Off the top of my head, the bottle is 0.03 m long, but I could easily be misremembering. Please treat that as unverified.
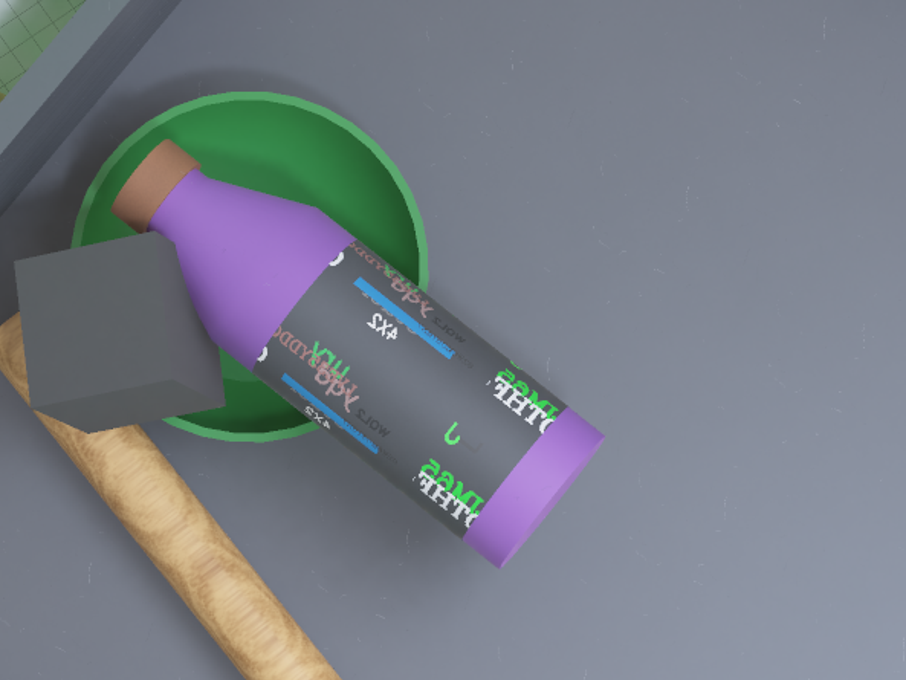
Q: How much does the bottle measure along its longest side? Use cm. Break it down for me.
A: Distance from the camera ≈ 145.1 cm
Edge pixels: (135, 172), (553, 503)
Apparent size = √((553 − 135)² + (503 − 172)²) = 533 px
Focal length ≈ 4600 px
Real size = distance from the camera × apparent size ÷ focal length = 145.1 × 533 ÷ 4600 = 16.8 cm
